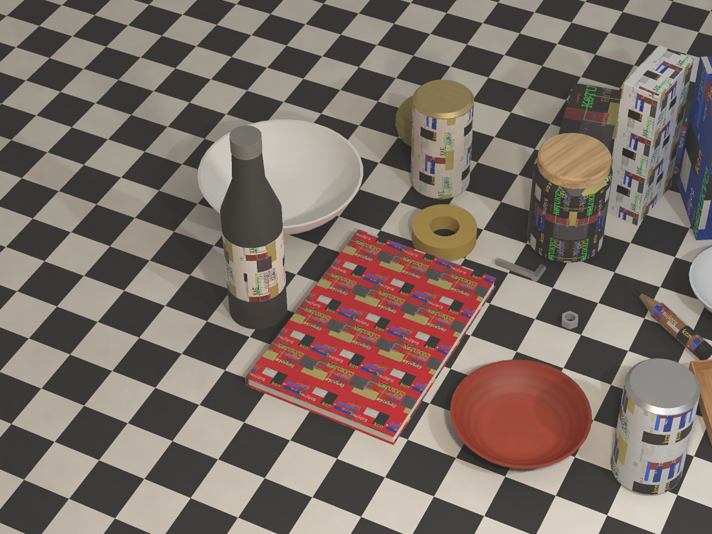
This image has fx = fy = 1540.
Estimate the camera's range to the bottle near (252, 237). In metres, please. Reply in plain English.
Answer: It's 1.48 m away.
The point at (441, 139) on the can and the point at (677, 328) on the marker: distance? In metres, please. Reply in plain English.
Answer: About 0.32 m, straight-line.
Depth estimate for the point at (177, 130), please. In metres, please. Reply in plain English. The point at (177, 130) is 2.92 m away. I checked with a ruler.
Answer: It's 2.92 m away.
